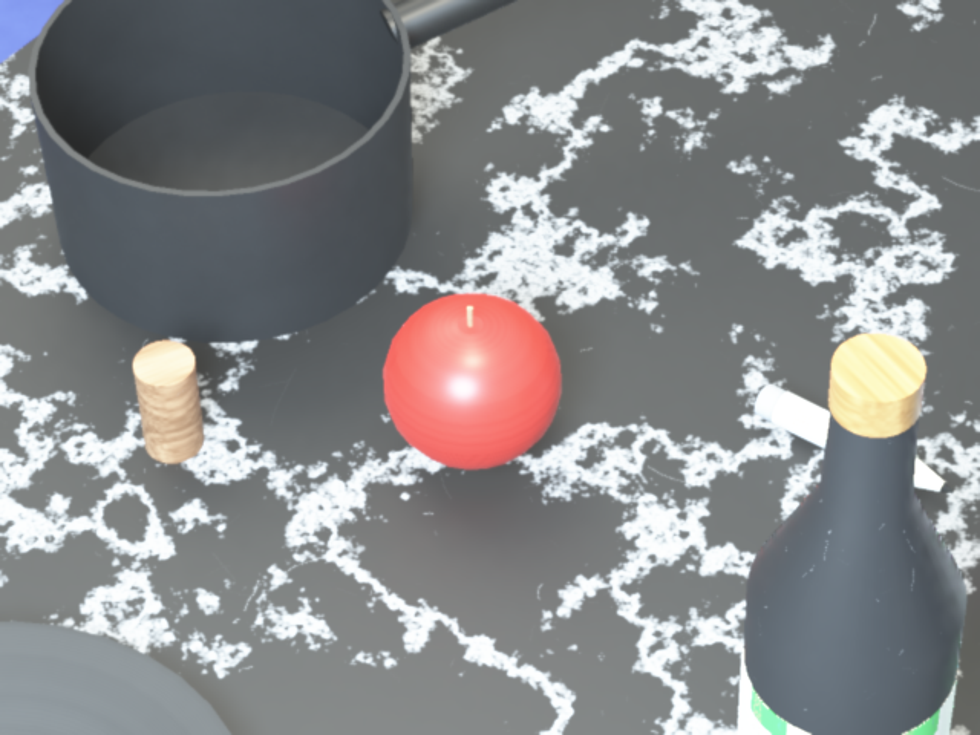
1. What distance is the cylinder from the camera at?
The depth is 1410 millimeters.
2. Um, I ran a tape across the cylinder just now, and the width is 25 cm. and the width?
Roughly 25 millimeters. The 25 cm figure must have the wrong number or unit.
